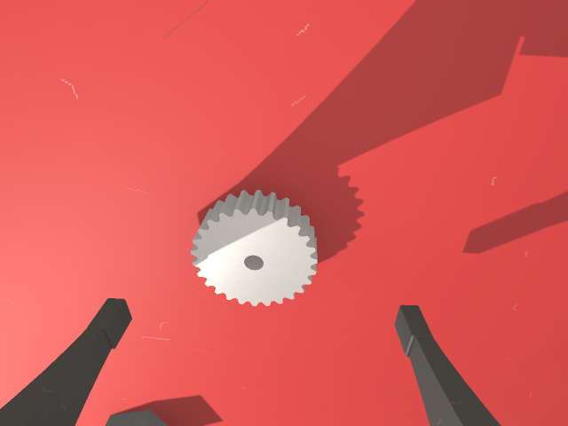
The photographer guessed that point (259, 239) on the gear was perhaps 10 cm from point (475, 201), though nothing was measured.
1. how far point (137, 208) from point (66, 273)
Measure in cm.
6.1
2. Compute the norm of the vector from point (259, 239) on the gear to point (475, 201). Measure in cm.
8.4
